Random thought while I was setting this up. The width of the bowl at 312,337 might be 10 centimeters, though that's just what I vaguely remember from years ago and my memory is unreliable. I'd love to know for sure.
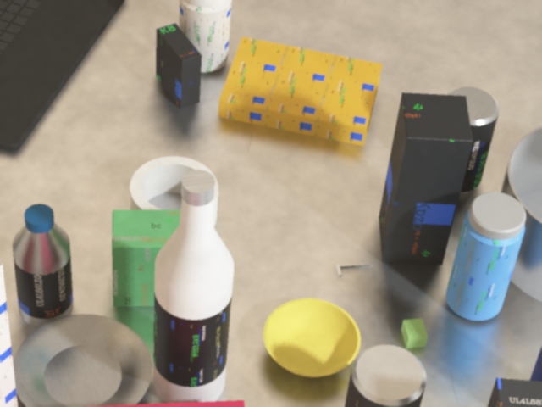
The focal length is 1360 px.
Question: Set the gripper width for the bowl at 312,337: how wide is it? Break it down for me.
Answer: Depth ≈ 146.4 cm
Opposite edges: (263, 337), (360, 337)
Size in pixels = 360 − 263 = 97 px
Actual size = depth × size in pixels ÷ focal length = 146.4 × 97 ÷ 1360 = 10.4 cm
